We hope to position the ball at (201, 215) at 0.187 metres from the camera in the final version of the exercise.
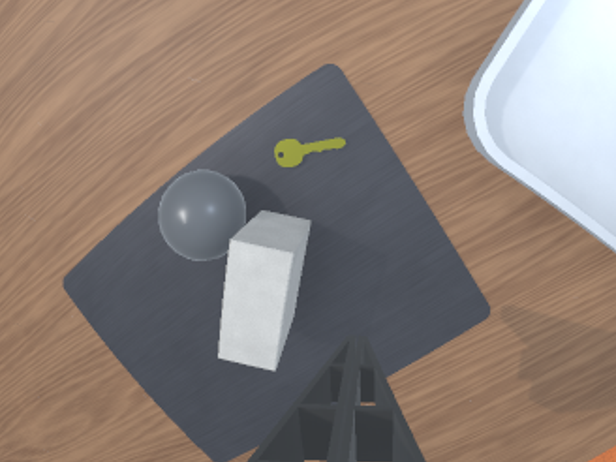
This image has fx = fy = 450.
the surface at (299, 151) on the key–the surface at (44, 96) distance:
0.215 metres
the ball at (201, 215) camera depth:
0.256 metres
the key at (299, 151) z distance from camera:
0.291 metres
